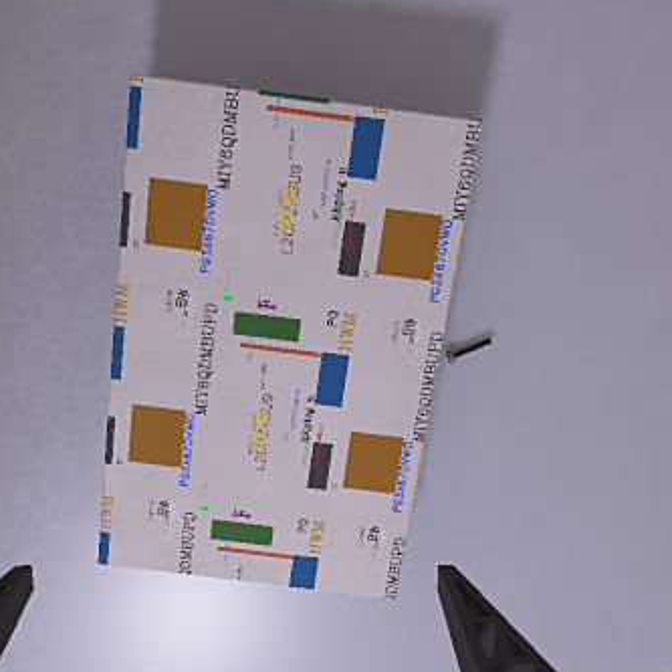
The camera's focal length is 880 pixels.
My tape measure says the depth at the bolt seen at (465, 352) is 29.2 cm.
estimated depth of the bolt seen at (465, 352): 29.2 cm
